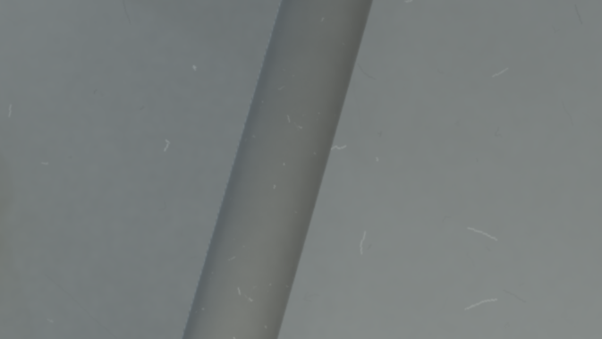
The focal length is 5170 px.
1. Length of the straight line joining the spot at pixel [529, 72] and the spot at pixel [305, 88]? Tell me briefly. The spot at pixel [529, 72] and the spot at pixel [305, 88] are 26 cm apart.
26 cm
